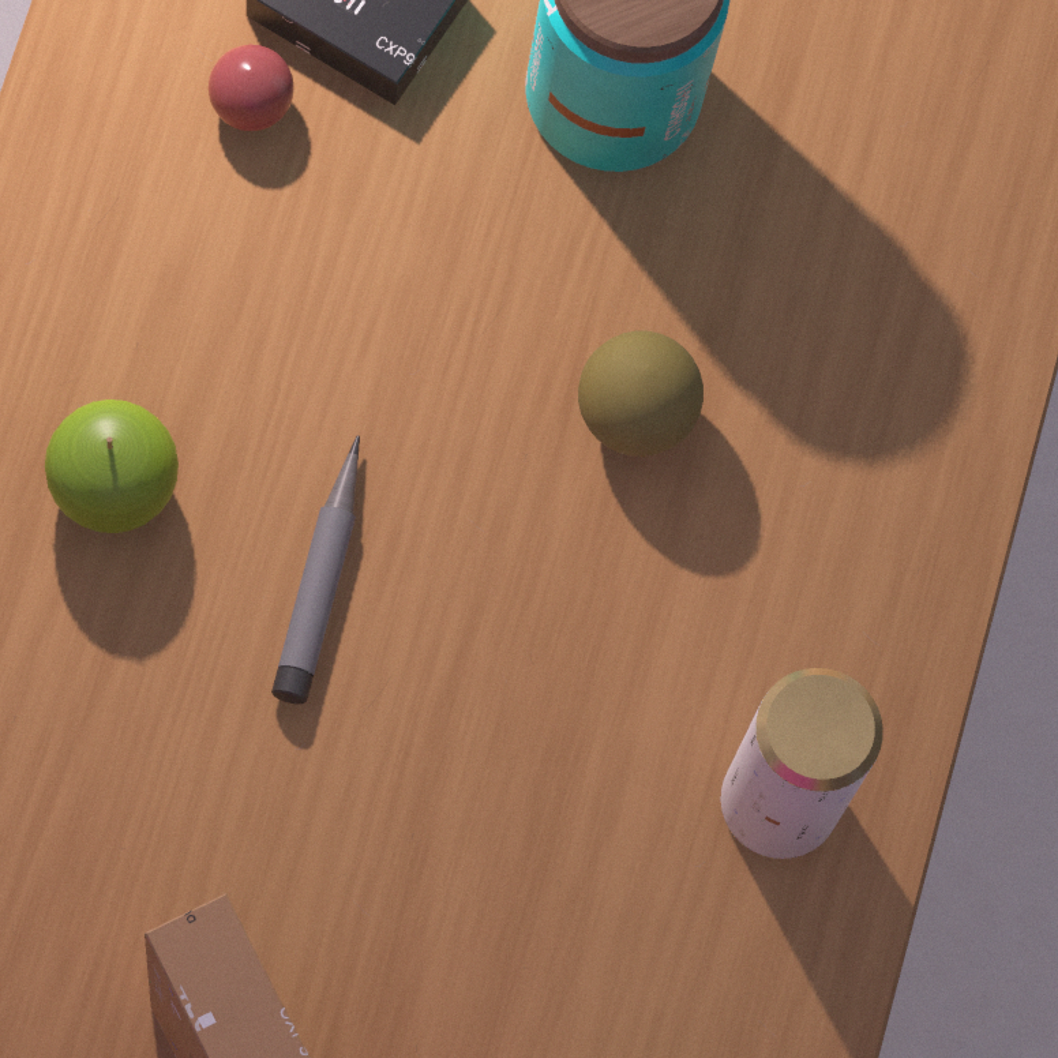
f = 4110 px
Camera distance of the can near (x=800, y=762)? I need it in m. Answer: about 1.7 m
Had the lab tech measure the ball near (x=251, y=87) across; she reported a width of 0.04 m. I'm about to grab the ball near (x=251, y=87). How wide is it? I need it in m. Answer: 0.04 m
